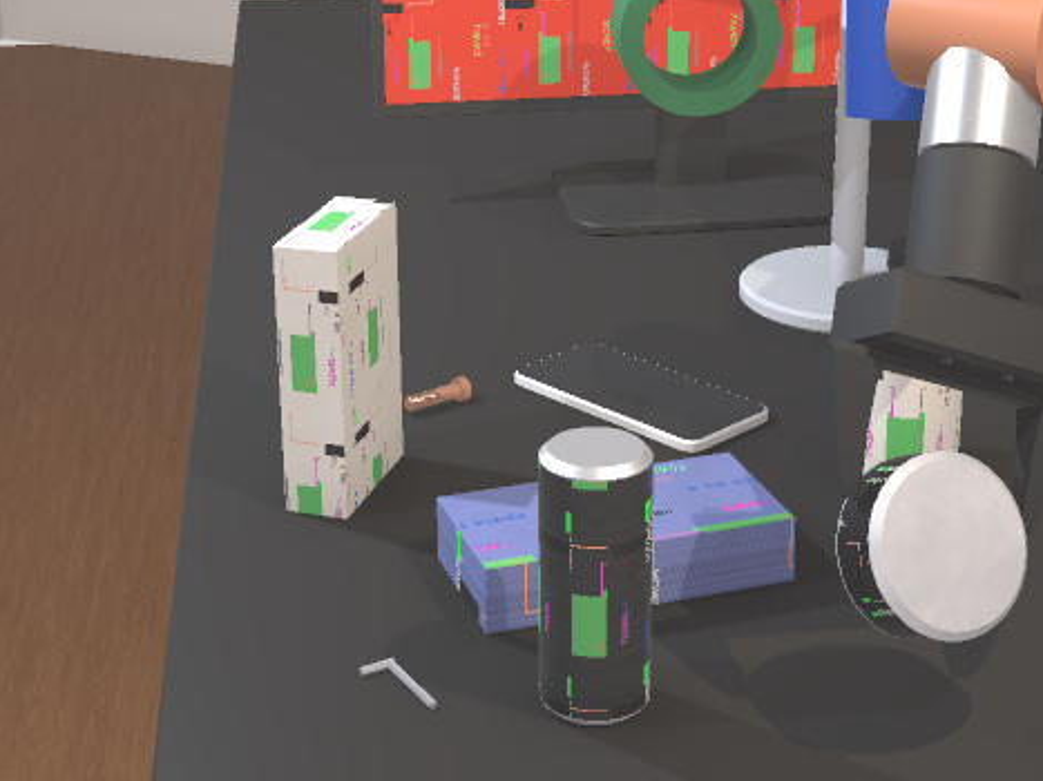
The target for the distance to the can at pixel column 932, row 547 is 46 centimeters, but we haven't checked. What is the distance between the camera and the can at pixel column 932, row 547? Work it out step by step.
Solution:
Actual size ≈ 8.9 cm
Endpoints: (837, 556), (1026, 537)
Apparent size = √((1026 − 837)² + (556 − 537)²) = 190 px
Focal length ≈ 2140 px
Depth = focal length × actual size ÷ apparent size = 2140 × 8.9 ÷ 190 = 100.2 cm
